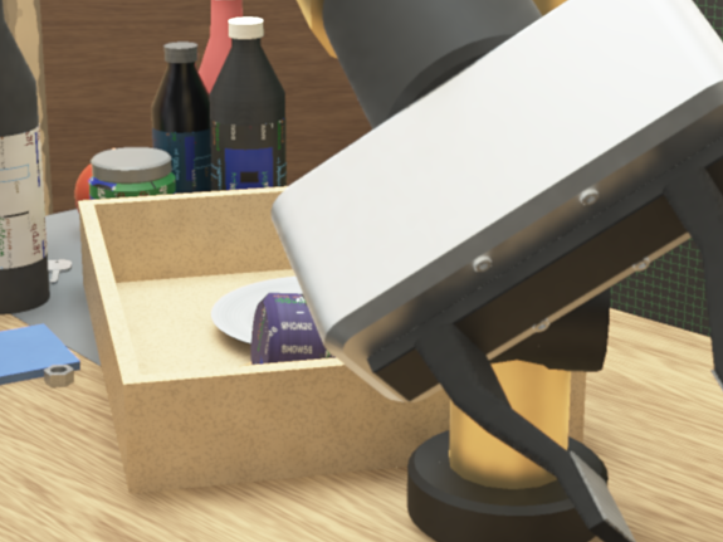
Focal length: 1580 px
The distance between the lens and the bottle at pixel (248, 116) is 1366 millimetres.
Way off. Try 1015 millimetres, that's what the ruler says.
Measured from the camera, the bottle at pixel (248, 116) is 1015 millimetres away.
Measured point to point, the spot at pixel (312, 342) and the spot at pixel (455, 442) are 118 millimetres apart.
